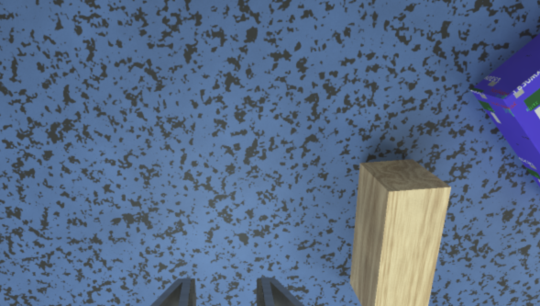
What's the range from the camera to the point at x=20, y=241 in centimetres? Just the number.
26.3

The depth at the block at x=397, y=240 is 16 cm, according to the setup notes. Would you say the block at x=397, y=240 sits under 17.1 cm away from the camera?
yep

